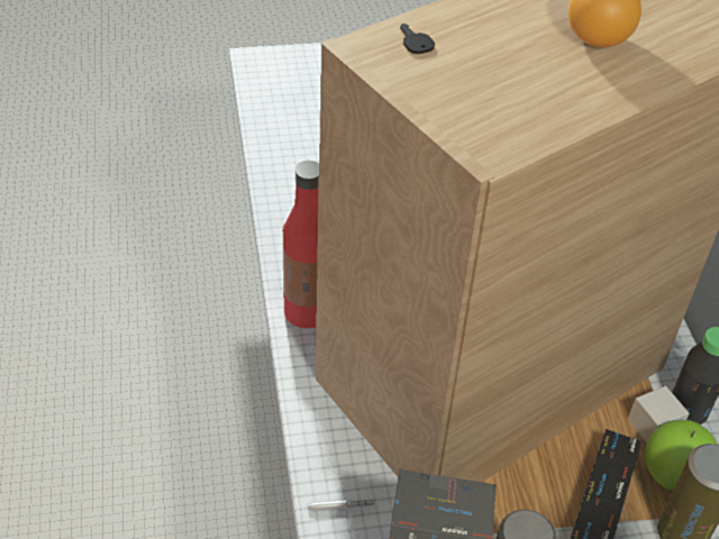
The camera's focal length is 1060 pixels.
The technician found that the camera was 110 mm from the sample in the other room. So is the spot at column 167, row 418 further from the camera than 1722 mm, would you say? Yes.
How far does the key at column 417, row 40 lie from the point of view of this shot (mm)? 913
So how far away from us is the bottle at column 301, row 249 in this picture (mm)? 1205
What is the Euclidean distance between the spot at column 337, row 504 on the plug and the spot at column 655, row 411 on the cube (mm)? 369
